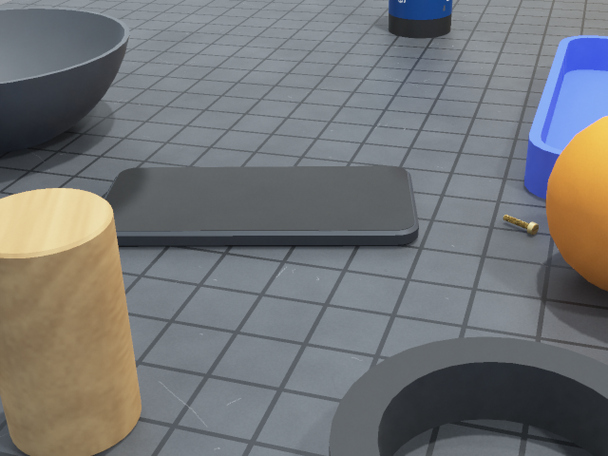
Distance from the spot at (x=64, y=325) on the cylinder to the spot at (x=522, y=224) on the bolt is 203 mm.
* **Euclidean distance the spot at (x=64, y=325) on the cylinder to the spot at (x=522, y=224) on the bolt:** 203 mm
